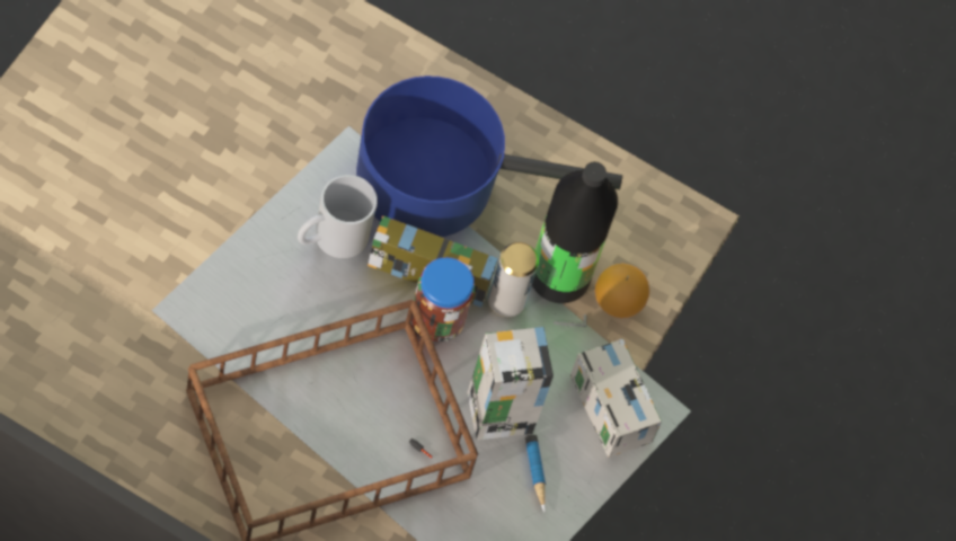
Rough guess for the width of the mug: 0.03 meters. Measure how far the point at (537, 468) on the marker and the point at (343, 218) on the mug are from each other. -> 0.46 meters
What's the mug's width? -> 0.08 meters
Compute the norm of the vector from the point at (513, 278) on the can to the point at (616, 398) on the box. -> 0.21 meters
